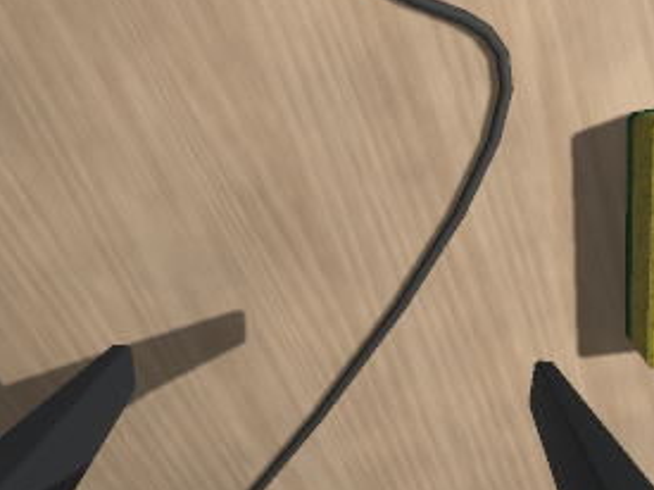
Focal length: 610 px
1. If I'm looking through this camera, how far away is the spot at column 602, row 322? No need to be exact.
25 centimetres
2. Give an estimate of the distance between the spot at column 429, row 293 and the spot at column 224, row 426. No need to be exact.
12 centimetres
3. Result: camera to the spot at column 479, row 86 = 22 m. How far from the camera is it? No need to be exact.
It looks closer to 22 centimetres, so I'd double-check that 22 m.
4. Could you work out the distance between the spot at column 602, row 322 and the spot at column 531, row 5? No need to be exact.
13 centimetres
